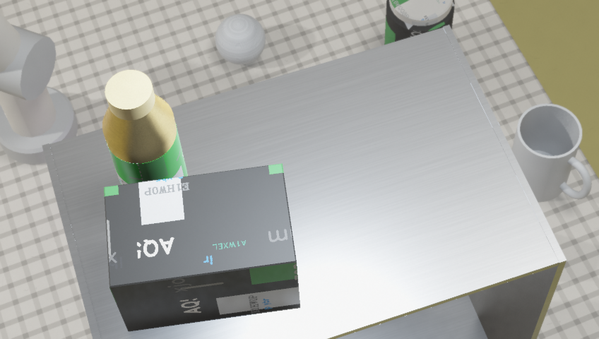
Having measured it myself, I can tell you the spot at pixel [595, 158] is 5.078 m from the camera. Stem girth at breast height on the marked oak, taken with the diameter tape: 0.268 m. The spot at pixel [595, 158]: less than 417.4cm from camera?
No.
